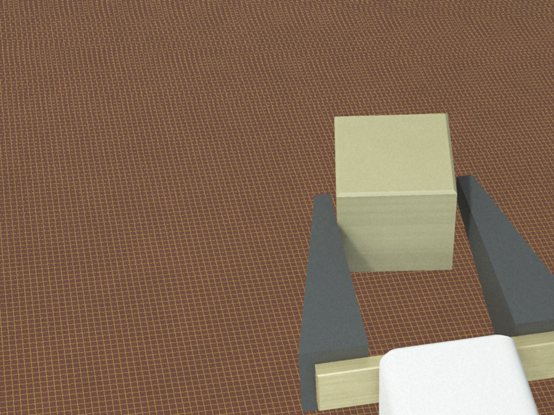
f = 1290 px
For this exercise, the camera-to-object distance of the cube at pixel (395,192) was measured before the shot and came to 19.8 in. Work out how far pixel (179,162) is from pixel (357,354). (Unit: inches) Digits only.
59.2
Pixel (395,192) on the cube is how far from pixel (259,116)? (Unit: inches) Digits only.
61.3
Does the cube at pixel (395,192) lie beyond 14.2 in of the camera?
Yes
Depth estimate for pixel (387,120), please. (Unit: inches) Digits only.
20.9
